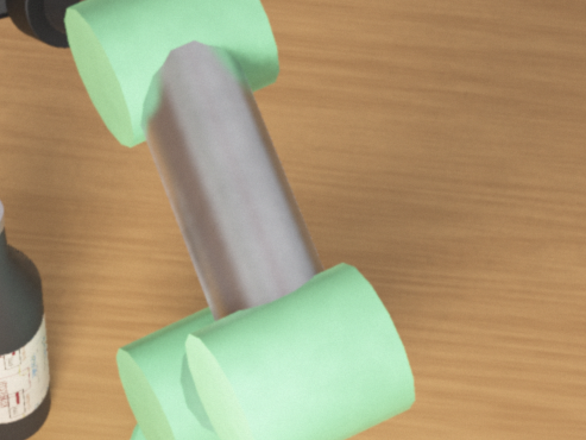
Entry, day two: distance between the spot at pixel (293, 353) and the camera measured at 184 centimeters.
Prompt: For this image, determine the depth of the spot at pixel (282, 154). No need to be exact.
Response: Relative to the camera, the spot at pixel (282, 154) sits at a depth of 226 centimeters.

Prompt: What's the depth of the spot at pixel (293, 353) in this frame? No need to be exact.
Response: The spot at pixel (293, 353) has a depth from the camera of 184 centimeters.

